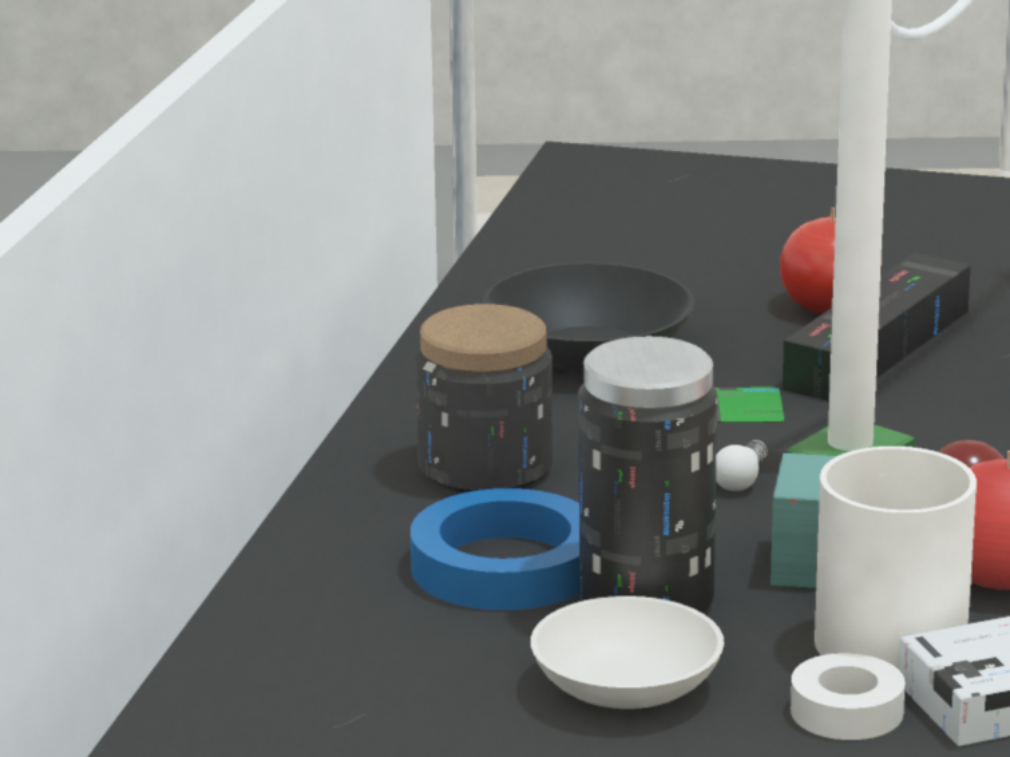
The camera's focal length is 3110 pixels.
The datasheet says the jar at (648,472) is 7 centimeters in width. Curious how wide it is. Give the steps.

Physical span ≈ 7.0 cm (as stated)
There's nothing to calculate: the width is 7.0 cm.
